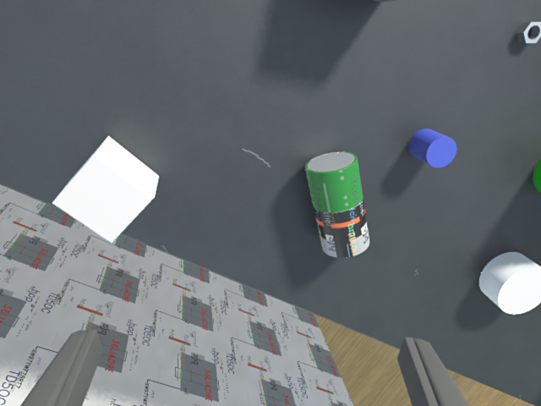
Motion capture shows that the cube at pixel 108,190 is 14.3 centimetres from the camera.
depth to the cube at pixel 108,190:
14.3 centimetres
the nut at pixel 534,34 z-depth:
17.5 centimetres
